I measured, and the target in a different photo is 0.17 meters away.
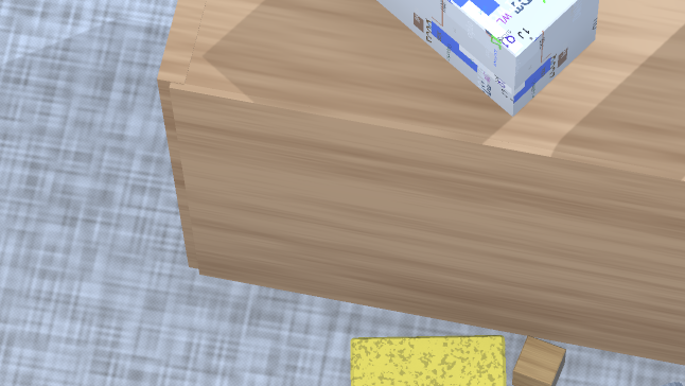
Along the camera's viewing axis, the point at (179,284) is 1.96 meters out.
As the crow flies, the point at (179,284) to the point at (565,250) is 0.27 meters.
